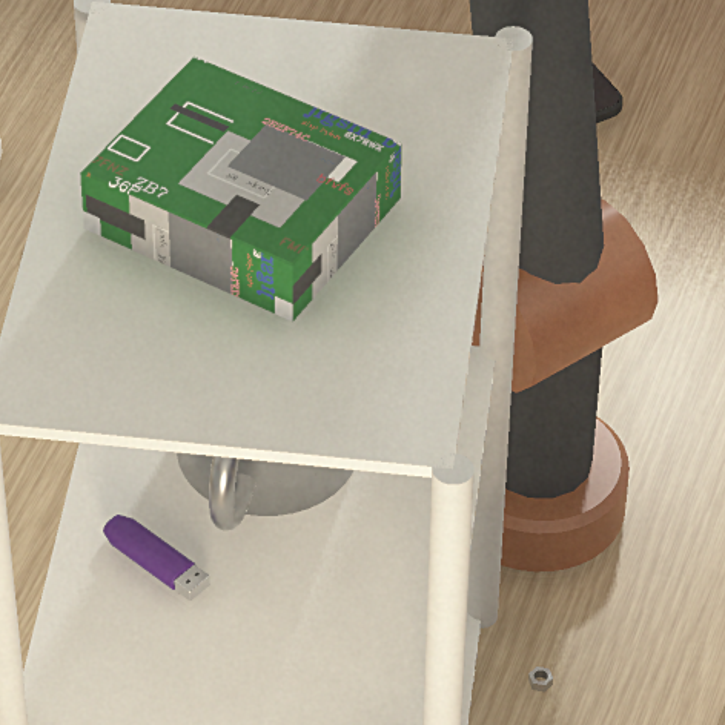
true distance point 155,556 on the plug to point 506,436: 19.5 centimetres
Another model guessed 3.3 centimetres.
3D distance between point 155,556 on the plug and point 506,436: 19.5 centimetres
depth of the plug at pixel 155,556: 132.5 centimetres
